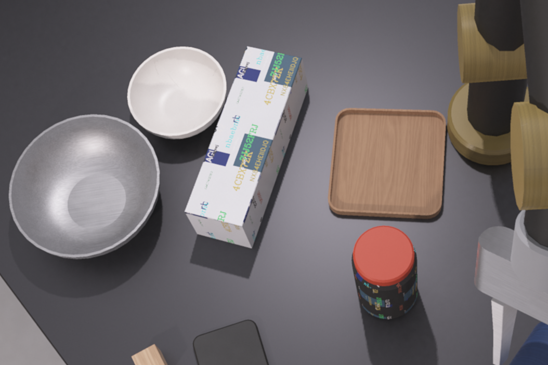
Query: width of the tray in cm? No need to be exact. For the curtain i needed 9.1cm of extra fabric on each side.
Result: 13cm, roughly.
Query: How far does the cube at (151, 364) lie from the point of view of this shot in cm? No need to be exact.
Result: Looks like 111cm.
